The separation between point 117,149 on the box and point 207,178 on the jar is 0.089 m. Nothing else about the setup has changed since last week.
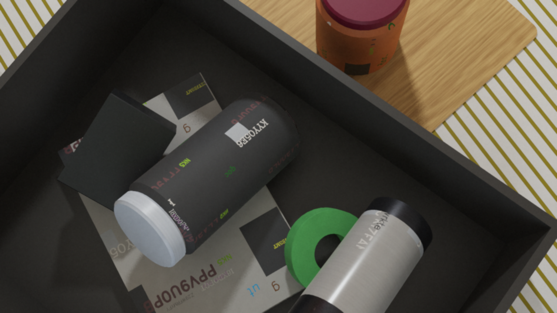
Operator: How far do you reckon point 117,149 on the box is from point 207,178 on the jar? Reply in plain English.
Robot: Based on your figure, 0.089 m.
